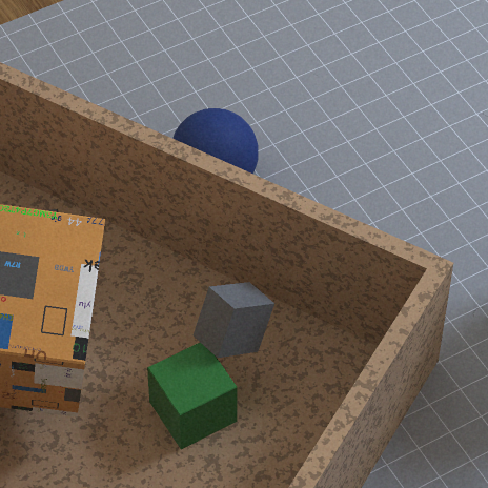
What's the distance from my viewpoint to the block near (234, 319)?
Approx. 78.9 centimetres
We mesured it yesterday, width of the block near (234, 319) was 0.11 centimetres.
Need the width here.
It looks closer to 2.9 centimetres, so I'd double-check that 0.11 centimetres.
